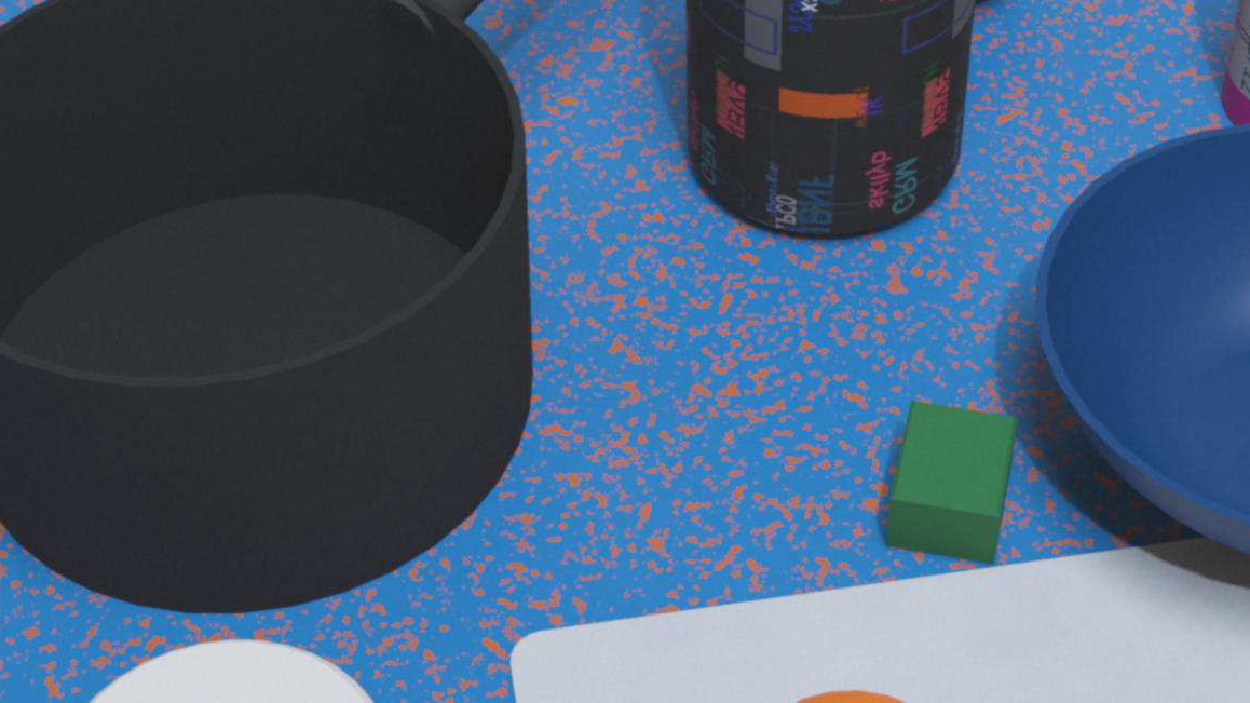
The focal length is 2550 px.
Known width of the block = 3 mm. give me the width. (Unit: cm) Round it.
About 3cm, going by the photo. Is 3 mm a typo?
